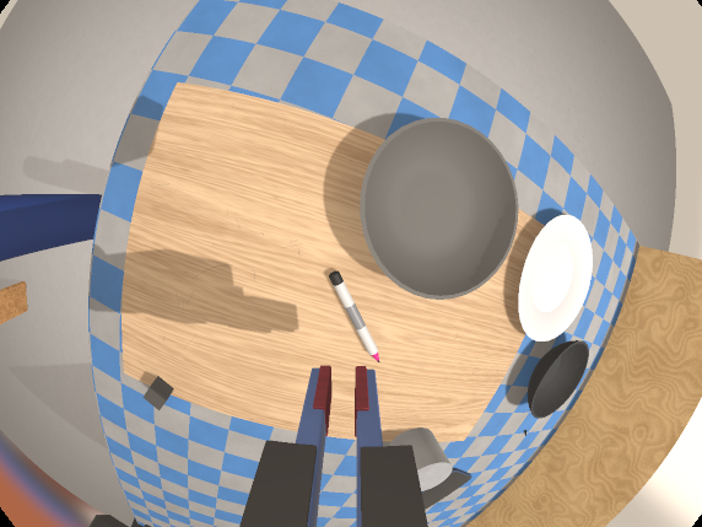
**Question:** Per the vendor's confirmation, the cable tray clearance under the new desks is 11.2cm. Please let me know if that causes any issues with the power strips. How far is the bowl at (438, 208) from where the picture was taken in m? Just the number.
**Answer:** 0.202

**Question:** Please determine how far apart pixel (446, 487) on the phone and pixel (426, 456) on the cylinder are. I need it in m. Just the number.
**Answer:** 0.181

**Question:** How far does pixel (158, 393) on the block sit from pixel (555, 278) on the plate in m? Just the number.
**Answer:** 0.421

